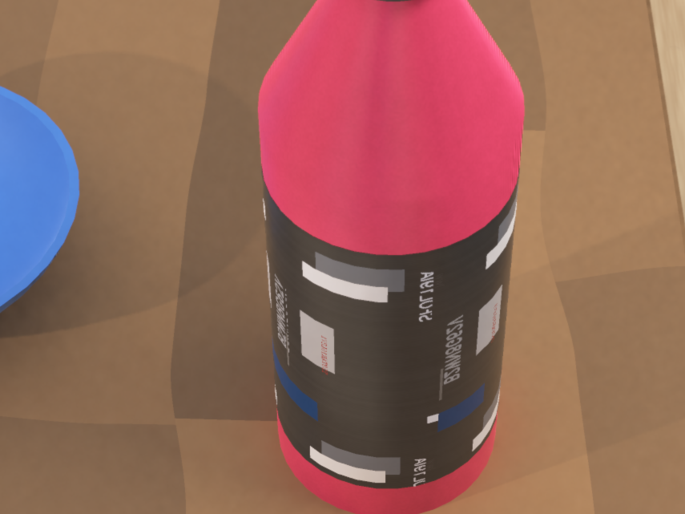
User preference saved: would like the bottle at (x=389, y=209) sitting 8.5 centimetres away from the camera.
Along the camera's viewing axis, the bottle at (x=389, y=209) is 42.7 centimetres out.
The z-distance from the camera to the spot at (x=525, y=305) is 57.7 centimetres.
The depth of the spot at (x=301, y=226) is 44.5 centimetres.
